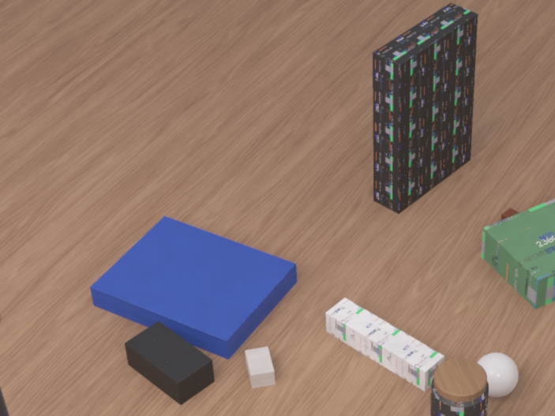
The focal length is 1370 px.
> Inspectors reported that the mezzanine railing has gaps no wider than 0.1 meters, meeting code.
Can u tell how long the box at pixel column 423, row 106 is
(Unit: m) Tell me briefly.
Estimated 0.3 meters.
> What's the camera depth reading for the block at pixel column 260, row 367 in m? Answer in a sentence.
Its depth is about 2 meters.
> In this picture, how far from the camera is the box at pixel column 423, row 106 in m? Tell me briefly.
Roughly 2.2 meters.
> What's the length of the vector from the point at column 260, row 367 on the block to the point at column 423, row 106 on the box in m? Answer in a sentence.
I'd say 0.5 meters.
